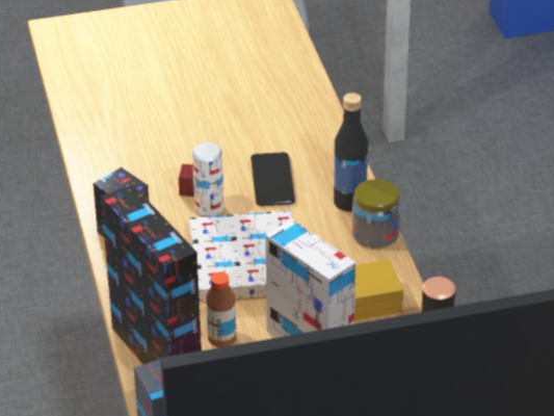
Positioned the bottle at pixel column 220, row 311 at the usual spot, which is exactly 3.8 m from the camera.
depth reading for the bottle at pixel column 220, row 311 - 3.8 m
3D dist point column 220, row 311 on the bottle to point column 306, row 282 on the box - 0.2 m
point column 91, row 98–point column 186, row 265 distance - 1.1 m
